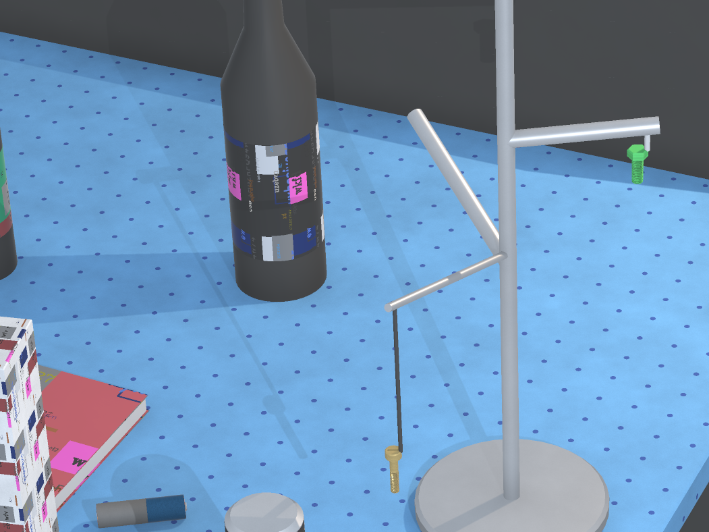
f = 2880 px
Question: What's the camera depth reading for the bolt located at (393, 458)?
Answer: About 1.93 meters.

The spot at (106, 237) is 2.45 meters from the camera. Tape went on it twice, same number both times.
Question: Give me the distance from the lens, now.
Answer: 2.45 meters.

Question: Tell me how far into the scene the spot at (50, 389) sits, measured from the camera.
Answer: About 2.24 meters.

